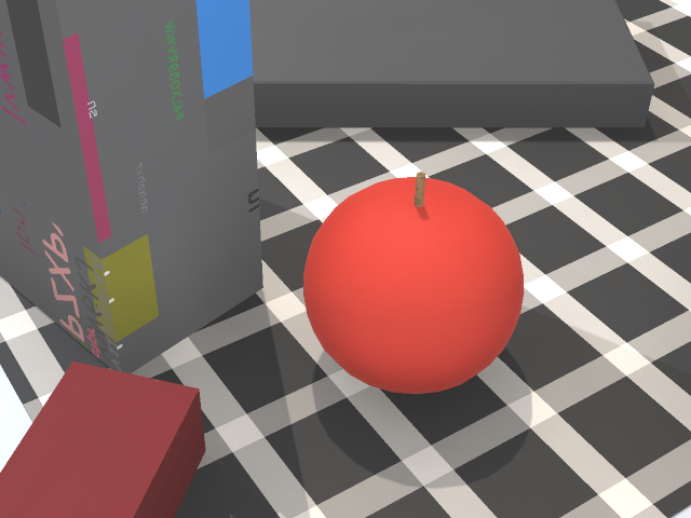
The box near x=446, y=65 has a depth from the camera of 42.3 cm.
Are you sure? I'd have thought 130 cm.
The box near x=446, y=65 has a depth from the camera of 42.3 cm.
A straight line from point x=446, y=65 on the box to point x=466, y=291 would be 16.5 cm long.
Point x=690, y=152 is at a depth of 41.7 cm.
